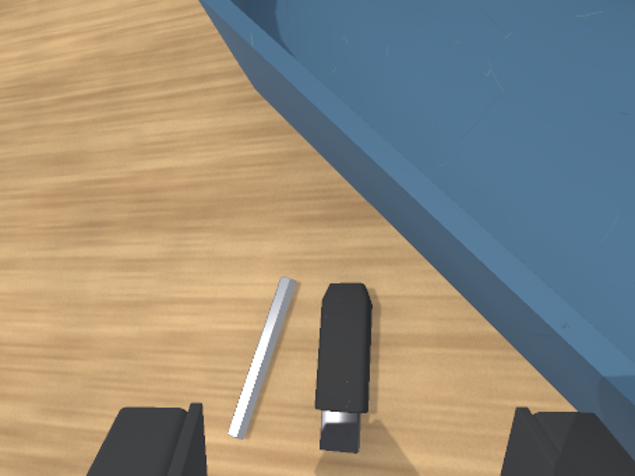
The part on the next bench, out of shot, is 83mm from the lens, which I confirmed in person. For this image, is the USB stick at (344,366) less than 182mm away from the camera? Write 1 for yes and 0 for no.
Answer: 1
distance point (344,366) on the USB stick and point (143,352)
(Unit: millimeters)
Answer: About 83mm
